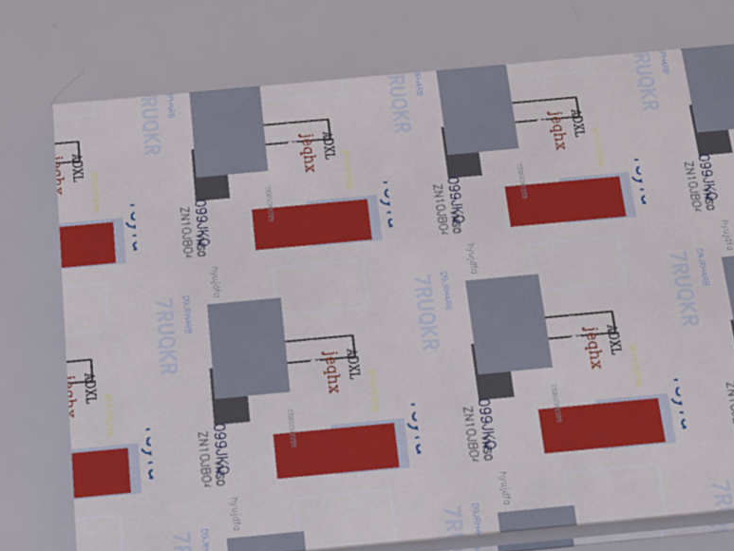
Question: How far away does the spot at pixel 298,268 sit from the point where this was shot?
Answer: 63.3 cm

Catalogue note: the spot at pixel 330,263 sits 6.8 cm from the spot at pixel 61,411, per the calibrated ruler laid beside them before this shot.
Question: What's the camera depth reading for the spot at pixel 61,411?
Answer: 62.9 cm

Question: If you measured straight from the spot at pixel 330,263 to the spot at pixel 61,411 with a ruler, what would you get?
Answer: 6.8 cm

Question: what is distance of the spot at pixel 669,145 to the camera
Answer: 65 cm

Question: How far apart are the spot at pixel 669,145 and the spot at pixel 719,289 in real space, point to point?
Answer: 3.9 cm

